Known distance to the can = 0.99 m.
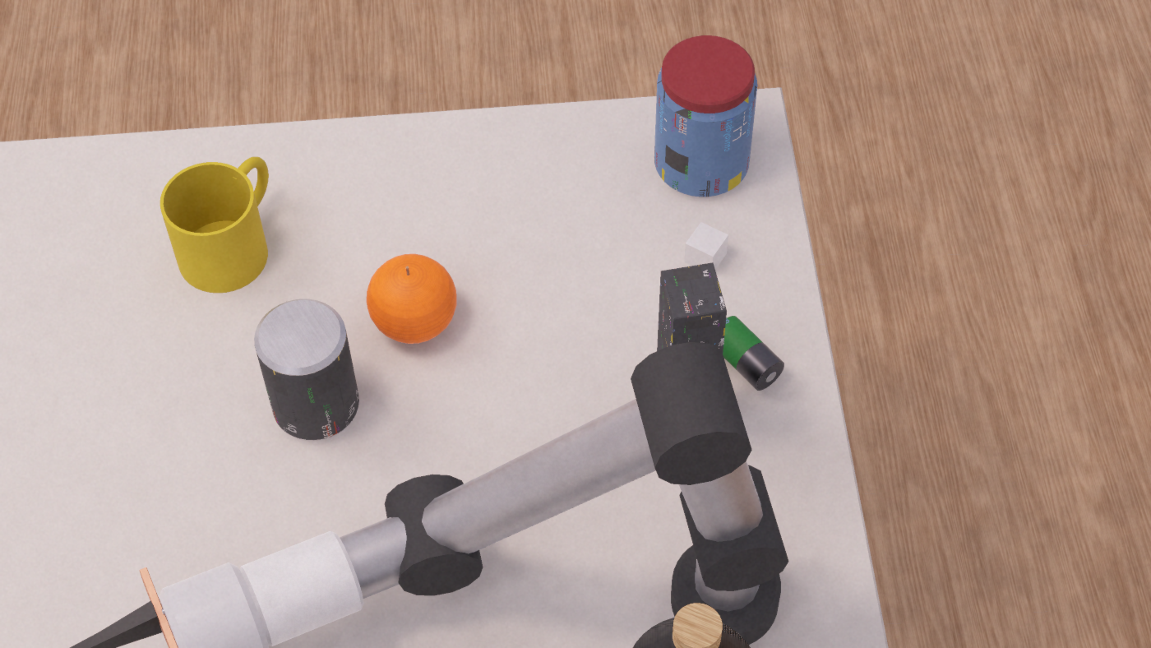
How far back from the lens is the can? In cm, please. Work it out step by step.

Depth = 99.0 cm, as given
So the depth is 99.0 cm.
